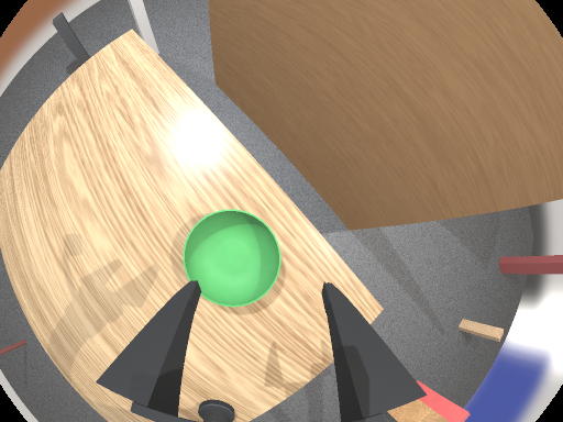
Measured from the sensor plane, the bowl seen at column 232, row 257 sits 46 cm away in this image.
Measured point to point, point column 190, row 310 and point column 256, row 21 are 99 cm apart.
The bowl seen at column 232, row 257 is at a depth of 46 cm.
